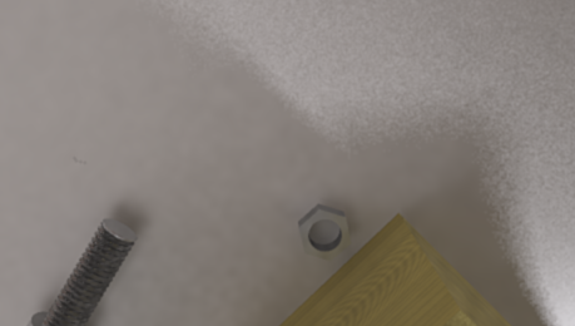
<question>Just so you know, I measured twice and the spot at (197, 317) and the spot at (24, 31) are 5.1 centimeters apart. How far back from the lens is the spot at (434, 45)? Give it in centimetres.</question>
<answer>11.3 centimeters</answer>
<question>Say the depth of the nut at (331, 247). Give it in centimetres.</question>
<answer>11.6 centimeters</answer>
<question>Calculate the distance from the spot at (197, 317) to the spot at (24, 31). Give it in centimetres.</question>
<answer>5.1 centimeters</answer>
